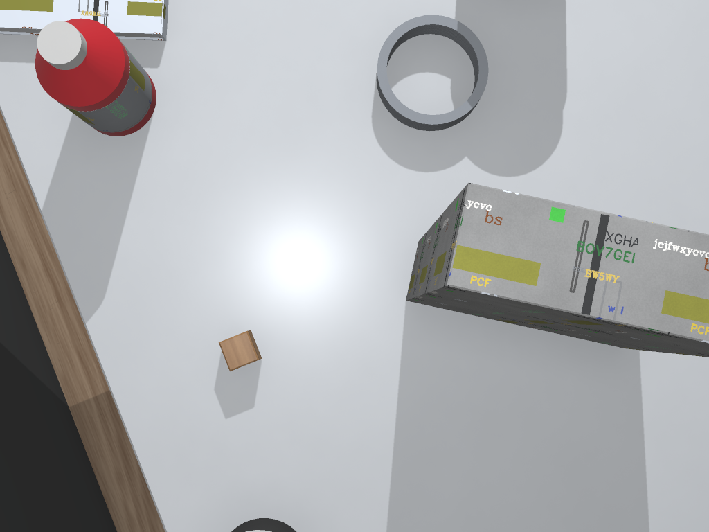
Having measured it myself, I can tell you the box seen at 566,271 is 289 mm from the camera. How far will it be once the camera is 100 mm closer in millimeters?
189 mm
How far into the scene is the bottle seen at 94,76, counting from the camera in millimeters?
432 mm
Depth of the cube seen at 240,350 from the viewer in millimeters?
489 mm
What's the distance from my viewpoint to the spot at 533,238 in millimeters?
290 mm
